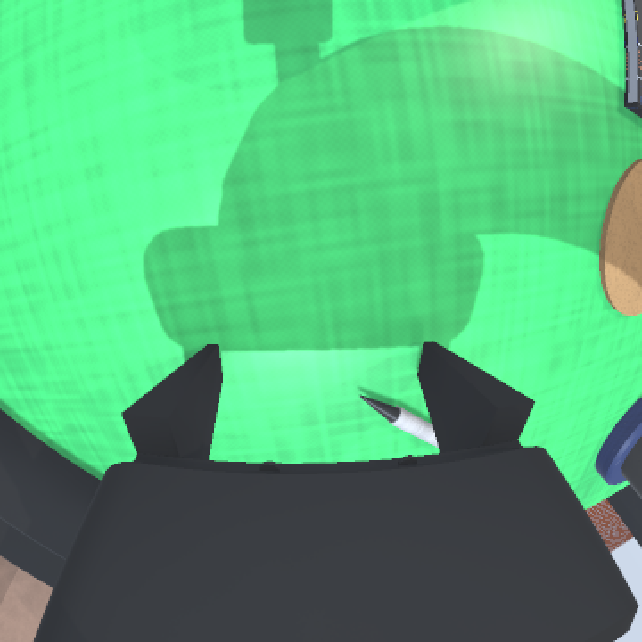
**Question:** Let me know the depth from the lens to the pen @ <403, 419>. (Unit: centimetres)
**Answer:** about 15.5 centimeters

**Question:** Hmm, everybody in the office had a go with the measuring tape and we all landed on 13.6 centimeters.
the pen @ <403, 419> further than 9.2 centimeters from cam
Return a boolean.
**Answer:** true

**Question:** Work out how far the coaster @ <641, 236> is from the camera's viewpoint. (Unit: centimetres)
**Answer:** about 11.6 centimeters

